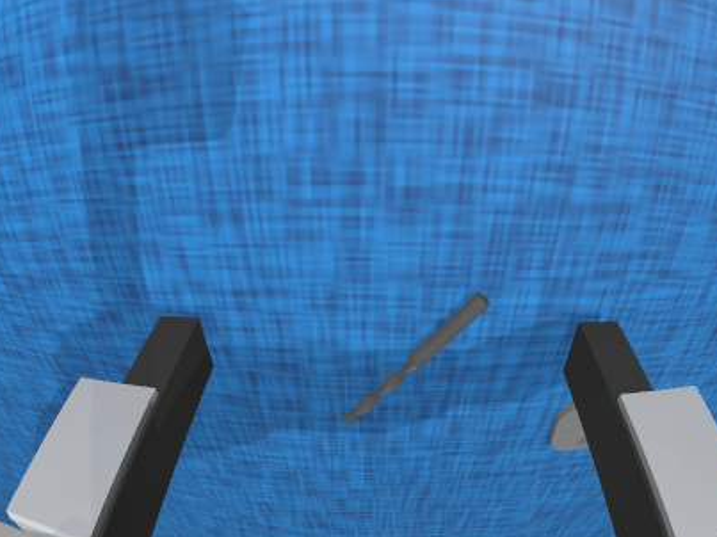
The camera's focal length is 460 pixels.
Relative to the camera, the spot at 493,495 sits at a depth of 17 cm.
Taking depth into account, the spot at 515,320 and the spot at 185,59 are 10 cm apart.
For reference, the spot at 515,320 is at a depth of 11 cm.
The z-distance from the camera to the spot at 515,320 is 11 cm.
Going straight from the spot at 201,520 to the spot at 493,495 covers 13 cm.
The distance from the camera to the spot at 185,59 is 8 cm.
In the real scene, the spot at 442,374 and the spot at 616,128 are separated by 8 cm, point to point.
